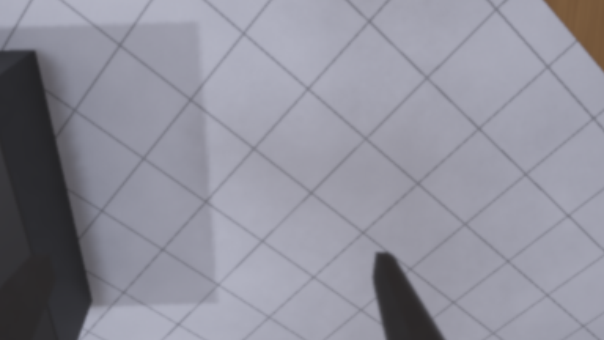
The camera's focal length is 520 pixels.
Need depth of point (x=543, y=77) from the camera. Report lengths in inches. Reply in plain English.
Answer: That's 8.8 inches.
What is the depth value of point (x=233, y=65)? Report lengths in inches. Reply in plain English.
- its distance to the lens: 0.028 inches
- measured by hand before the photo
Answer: About 8.1 inches, going by the photo. Is 0.028 inches a typo?
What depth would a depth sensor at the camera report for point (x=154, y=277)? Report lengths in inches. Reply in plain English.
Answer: It's roughly 9.7 inches from the lens.
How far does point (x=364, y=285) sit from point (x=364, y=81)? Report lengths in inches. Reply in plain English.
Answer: Somewhere around 4.1 inches.
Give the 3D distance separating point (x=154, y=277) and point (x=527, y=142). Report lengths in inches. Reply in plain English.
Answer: 7.1 inches
